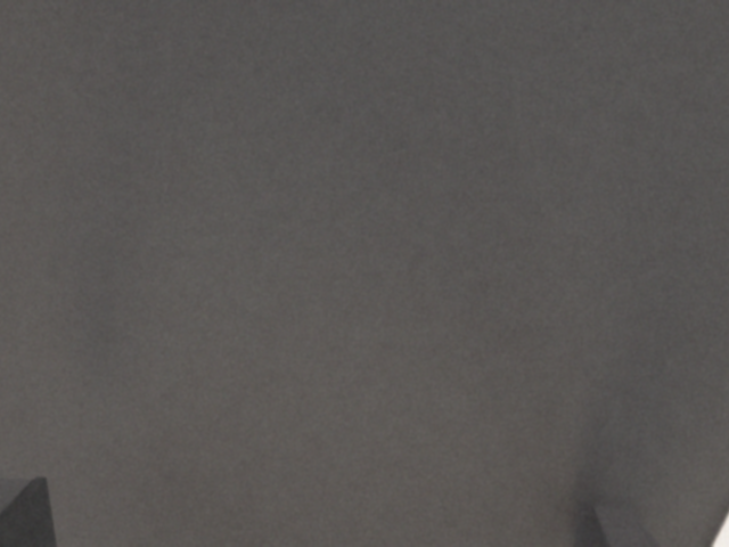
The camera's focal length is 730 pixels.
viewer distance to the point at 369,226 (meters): 0.101
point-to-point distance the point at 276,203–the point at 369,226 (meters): 0.014
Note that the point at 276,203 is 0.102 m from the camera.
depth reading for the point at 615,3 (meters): 0.088
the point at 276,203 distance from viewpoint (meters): 0.102
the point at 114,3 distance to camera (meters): 0.105
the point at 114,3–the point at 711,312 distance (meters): 0.091
